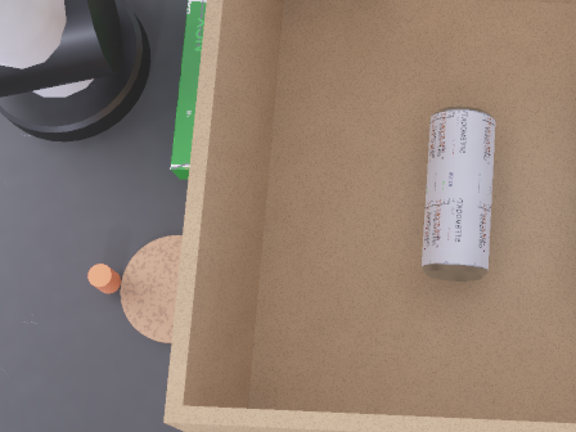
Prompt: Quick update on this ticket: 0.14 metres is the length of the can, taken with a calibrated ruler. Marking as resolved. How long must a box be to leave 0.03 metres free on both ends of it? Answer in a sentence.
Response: It works out to 0.2 metres.

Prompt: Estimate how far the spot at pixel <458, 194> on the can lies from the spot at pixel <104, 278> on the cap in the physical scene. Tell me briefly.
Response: 0.3 metres

